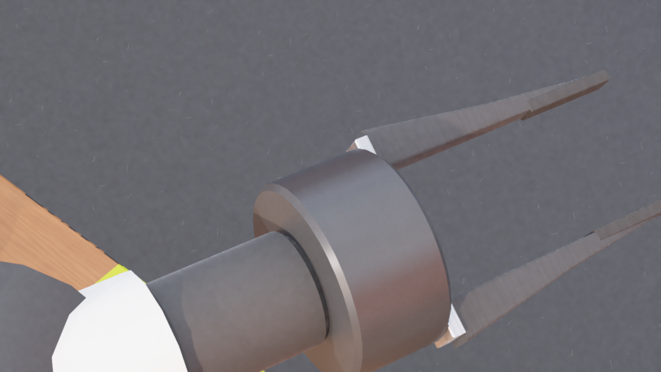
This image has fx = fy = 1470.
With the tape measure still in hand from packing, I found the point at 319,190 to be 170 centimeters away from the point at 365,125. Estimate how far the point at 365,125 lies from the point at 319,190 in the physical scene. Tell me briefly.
From what you told me, 170 centimeters.

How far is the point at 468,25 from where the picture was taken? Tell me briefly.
252.9 centimeters.

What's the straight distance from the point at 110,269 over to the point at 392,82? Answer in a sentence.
It comes to 146.4 centimeters.

